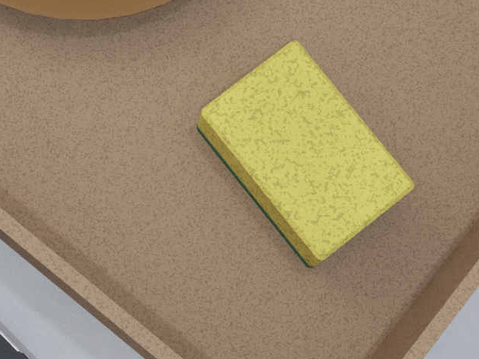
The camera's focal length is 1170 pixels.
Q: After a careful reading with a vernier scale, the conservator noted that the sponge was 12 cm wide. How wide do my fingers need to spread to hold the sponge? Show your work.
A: Real size = 12.0 cm (your figure)
So the width is 12.0 cm.
